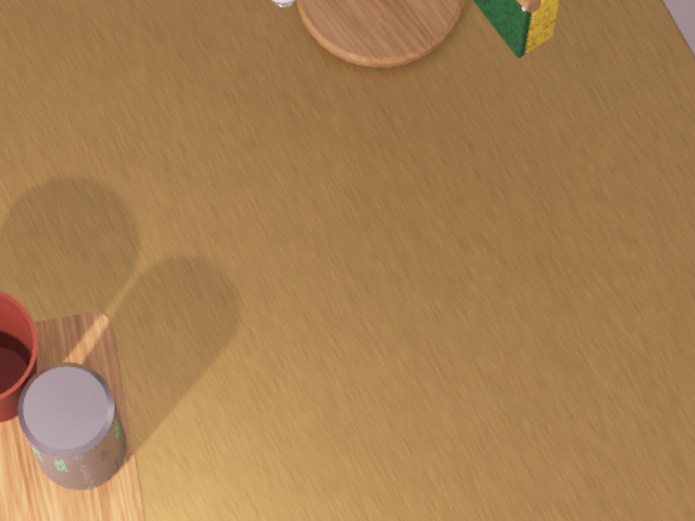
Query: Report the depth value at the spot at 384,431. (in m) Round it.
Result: 2
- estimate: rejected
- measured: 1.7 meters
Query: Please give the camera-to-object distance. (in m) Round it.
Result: 1.7
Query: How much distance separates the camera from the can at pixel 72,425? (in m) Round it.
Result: 1.6
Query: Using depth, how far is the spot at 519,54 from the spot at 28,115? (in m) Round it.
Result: 0.3
